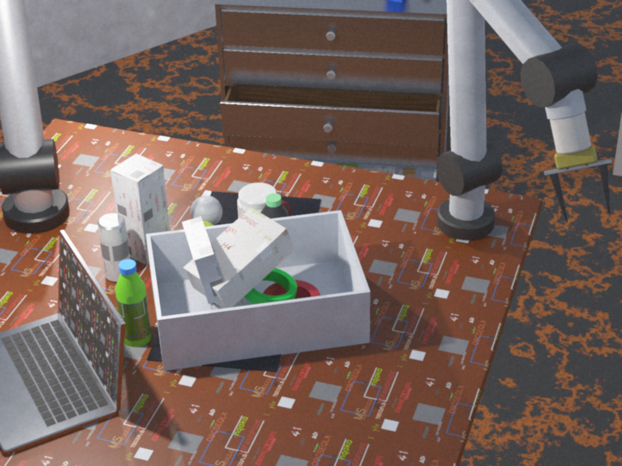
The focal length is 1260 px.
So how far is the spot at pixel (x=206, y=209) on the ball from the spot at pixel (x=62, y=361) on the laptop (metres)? 0.48
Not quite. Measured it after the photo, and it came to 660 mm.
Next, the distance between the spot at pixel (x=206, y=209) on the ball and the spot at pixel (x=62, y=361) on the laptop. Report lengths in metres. 0.66
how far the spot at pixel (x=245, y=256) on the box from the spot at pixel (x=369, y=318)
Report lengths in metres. 0.35
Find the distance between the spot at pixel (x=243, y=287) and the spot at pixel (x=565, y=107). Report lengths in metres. 0.91
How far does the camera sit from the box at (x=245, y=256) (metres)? 3.16
